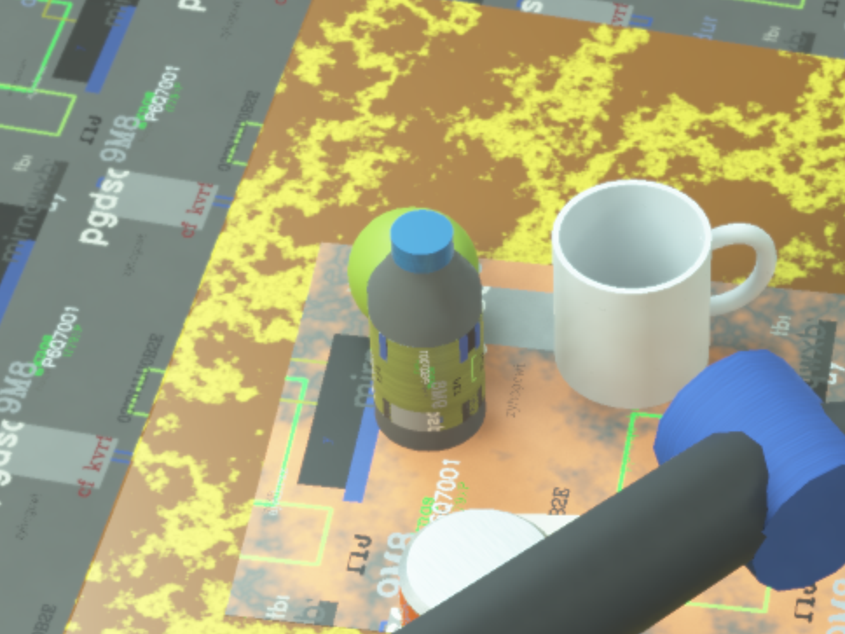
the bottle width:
0.05 meters
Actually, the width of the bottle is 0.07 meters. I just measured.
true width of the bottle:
0.07 meters
